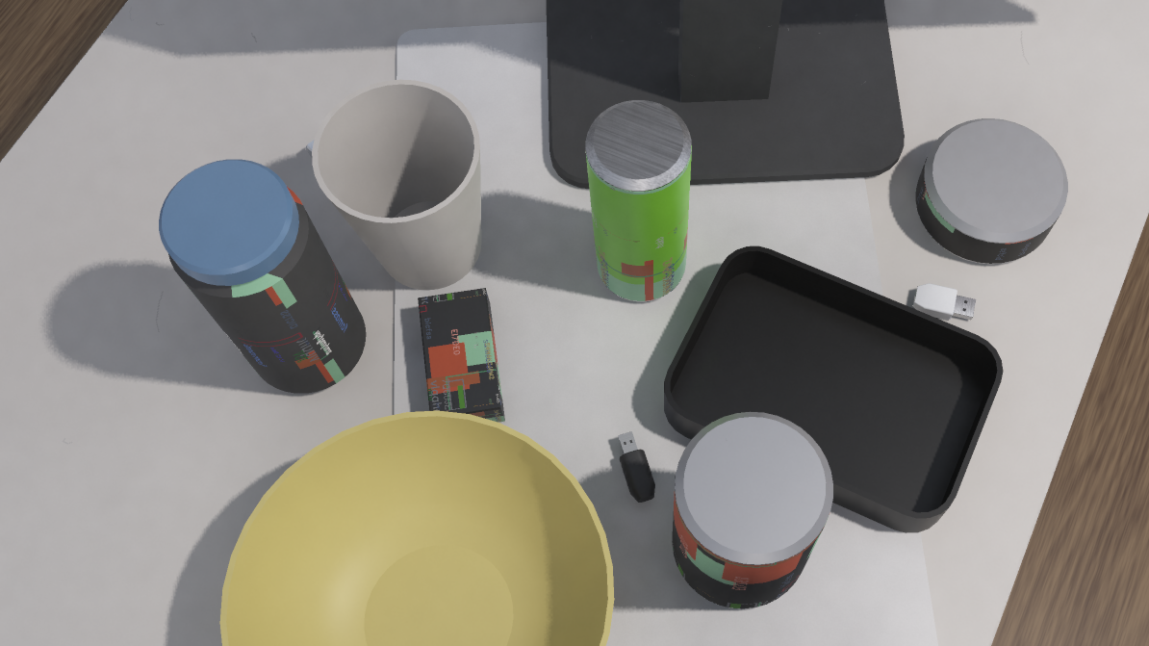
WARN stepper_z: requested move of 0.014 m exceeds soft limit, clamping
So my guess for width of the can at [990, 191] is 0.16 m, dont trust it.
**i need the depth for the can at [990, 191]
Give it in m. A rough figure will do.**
around 0.71 m

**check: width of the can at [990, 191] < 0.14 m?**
yes

